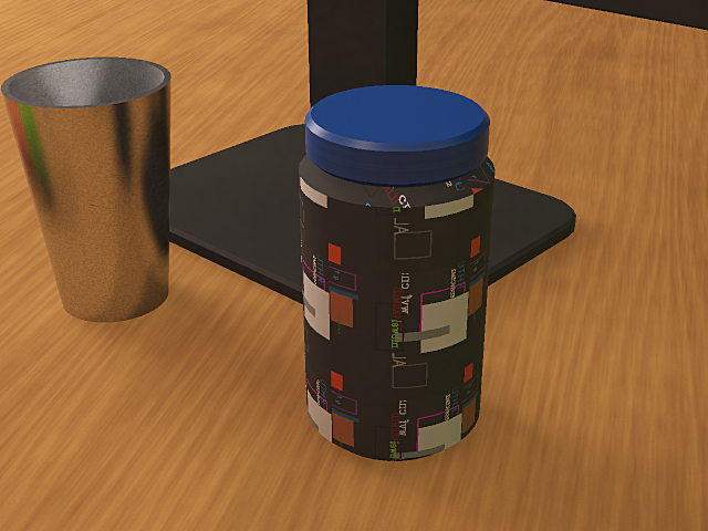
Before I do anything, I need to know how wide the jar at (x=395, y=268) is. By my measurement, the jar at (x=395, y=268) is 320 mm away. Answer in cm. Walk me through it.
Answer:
Depth = 32.0 cm (as stated)
Opposite edges: (302, 273), (488, 273)
Apparent size = 488 - 302 = 186 px
Focal length ~ 1020 px
Real size = depth * apparent size / focal length = 32.0 * 186 / 1020 = 5.8 cm
